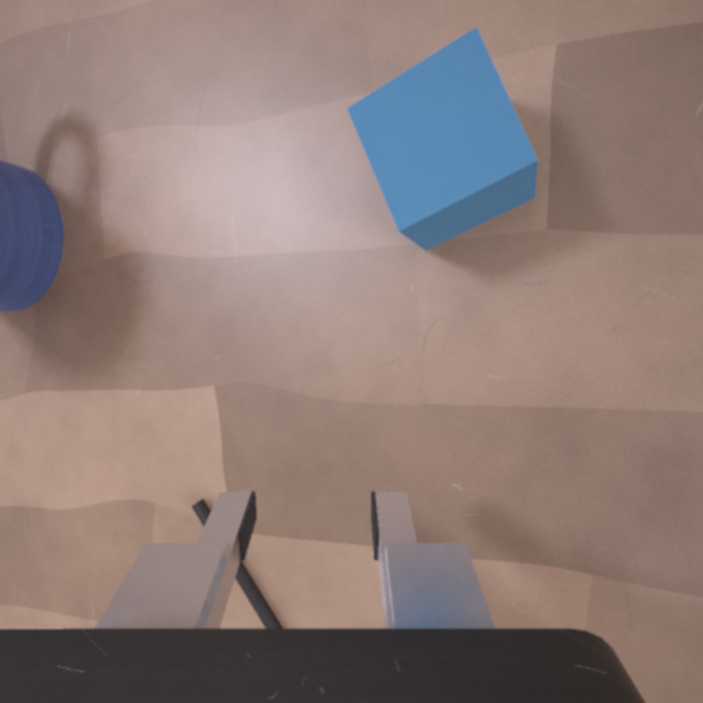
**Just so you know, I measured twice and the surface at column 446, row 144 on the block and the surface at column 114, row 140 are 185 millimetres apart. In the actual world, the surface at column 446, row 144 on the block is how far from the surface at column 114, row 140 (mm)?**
185 millimetres.

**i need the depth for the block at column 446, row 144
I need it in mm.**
146 millimetres.

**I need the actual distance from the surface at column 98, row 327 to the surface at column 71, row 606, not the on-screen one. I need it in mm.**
159 millimetres.

